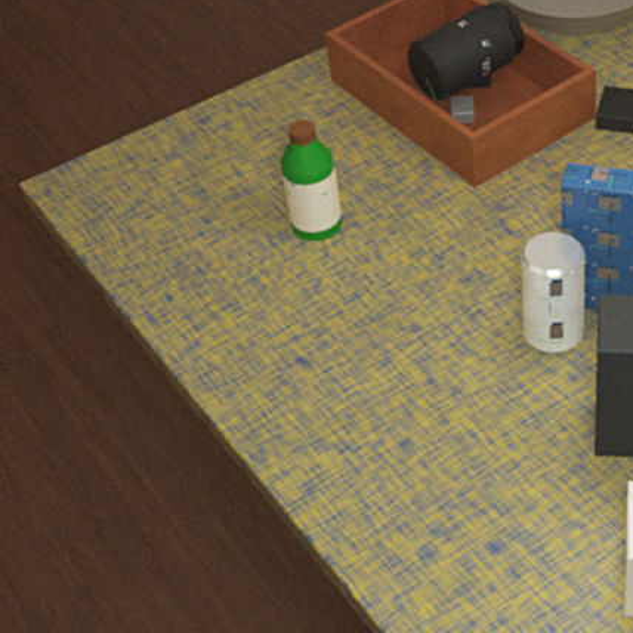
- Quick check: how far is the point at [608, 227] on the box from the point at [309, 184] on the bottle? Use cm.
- 36 cm
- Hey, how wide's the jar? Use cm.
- 8 cm
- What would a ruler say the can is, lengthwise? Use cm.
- 13 cm
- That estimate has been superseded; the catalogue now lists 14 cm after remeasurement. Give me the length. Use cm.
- 14 cm
